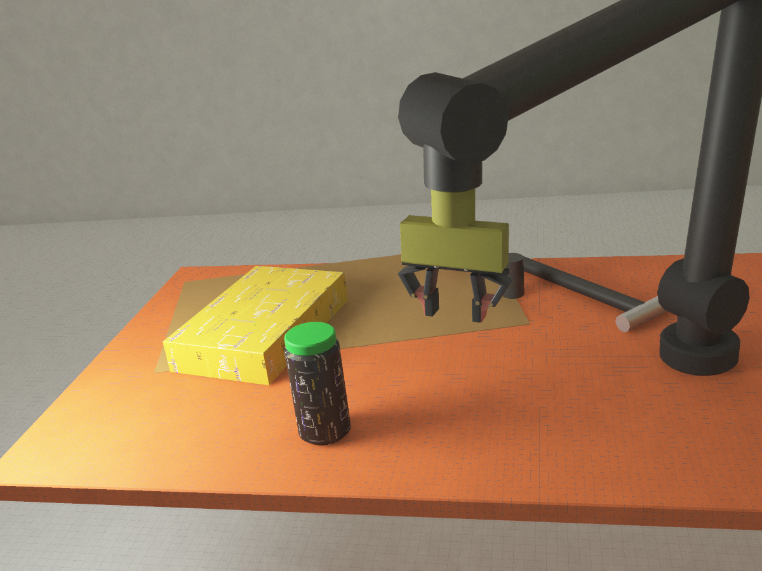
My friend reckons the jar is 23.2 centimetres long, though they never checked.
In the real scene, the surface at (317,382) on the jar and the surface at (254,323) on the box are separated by 28.8 centimetres, point to point.
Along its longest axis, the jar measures 15.7 centimetres.
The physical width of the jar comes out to 6.7 centimetres.
